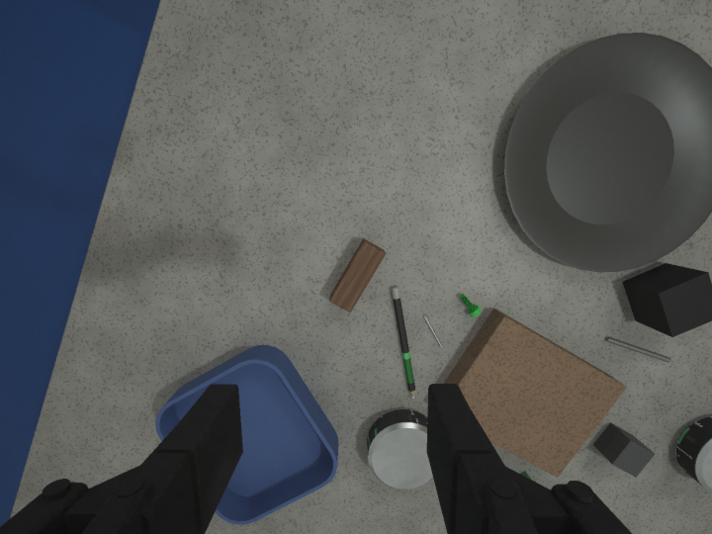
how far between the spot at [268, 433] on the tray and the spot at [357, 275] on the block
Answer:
8.9 inches
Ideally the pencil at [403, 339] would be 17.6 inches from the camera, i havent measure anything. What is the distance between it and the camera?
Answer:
16.6 inches
